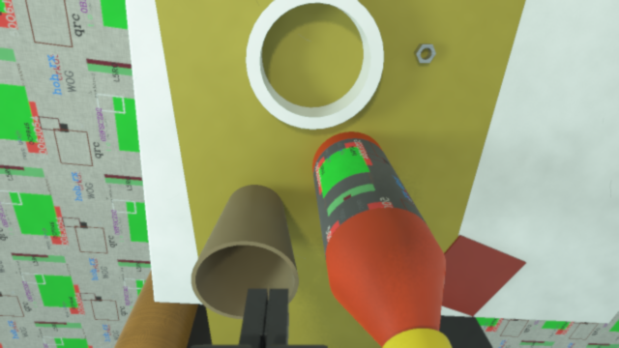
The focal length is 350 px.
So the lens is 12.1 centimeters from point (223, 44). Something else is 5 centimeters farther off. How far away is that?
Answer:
17.1 centimeters
